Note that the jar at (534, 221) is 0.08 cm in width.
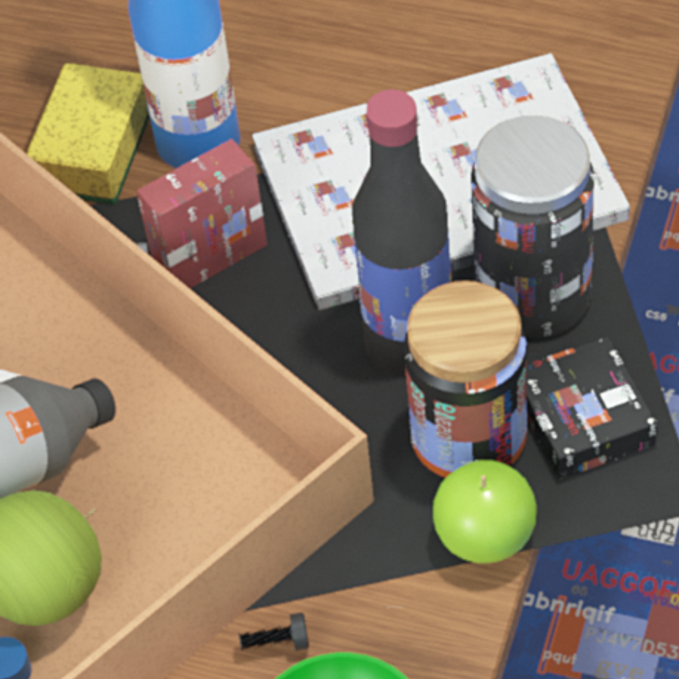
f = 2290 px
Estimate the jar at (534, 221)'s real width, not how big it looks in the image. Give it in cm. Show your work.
0.08 cm can't be right, so I'll go by the picture.
Distance from the camera ≈ 146.5 cm
Opposite edges: (472, 227), (592, 227)
Size in the image = 592 − 472 = 120 px
Real size = distance from the camera × size in the image ÷ focal length = 146.5 × 120 ÷ 2290 = 7.7 cm
